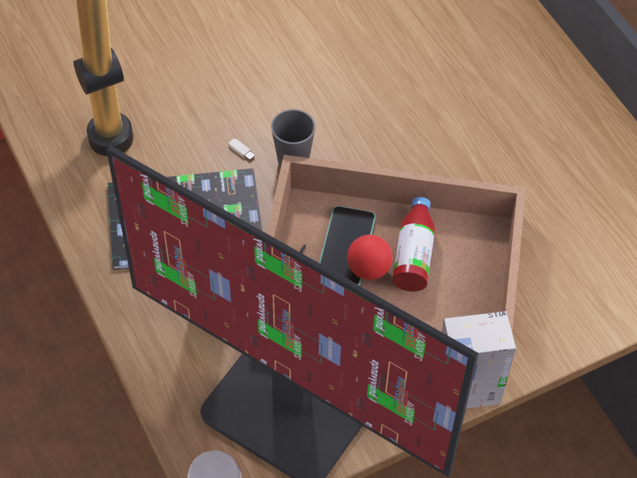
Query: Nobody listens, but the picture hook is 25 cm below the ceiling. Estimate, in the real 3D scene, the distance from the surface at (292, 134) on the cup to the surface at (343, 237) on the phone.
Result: 21 cm
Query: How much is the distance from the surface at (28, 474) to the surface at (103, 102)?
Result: 100 cm
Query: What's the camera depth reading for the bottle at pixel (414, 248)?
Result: 214 cm
